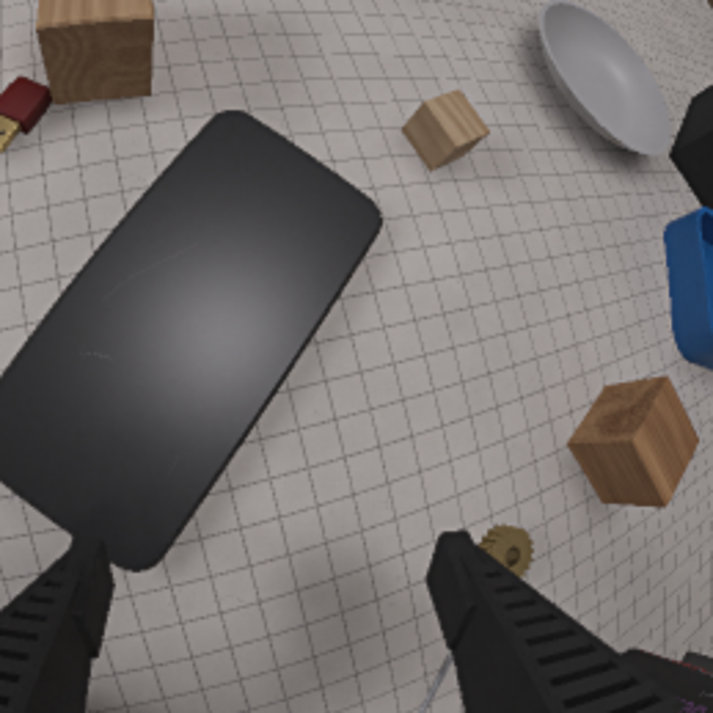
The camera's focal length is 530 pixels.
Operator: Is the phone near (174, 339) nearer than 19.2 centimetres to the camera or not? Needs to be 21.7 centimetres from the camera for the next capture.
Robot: yes
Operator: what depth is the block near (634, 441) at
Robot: 18.8 centimetres
